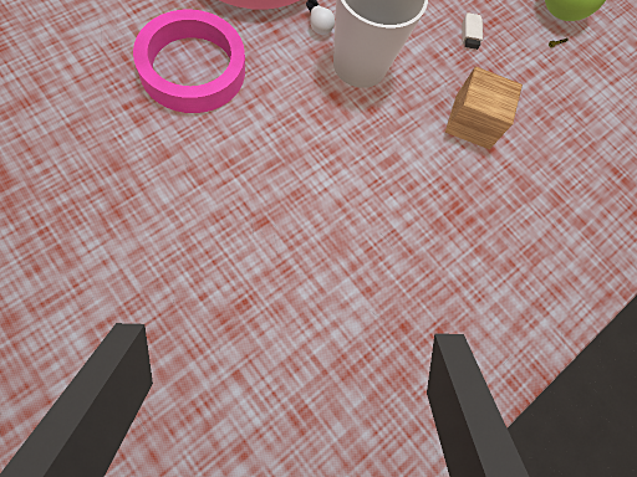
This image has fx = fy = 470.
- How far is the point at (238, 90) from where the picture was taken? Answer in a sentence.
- It's 45.8 cm away.
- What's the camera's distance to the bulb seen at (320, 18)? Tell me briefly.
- About 47.5 cm from the camera.
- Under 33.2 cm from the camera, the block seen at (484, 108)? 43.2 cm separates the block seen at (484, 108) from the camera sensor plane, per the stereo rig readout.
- no
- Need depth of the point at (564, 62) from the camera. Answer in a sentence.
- The camera is 52.8 cm from the point at (564, 62).
